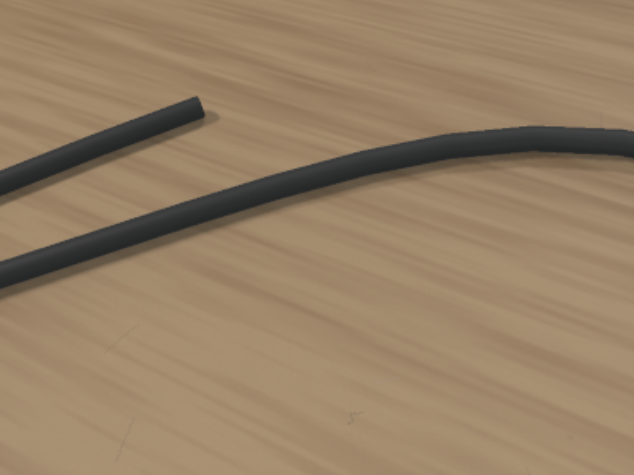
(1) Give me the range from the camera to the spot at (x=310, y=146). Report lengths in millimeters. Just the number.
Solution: 225
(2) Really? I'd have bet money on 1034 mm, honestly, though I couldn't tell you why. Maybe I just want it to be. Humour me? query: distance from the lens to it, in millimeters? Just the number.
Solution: 225
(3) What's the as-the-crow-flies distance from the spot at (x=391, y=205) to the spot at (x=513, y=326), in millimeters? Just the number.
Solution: 43
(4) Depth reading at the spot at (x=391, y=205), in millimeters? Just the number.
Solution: 206
